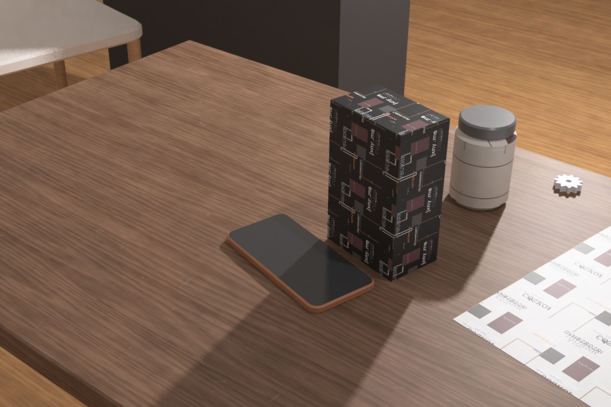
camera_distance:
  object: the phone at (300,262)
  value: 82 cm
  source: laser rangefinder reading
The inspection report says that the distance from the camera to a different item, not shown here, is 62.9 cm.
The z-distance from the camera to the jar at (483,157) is 87.8 cm.
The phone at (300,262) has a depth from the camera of 82 cm.
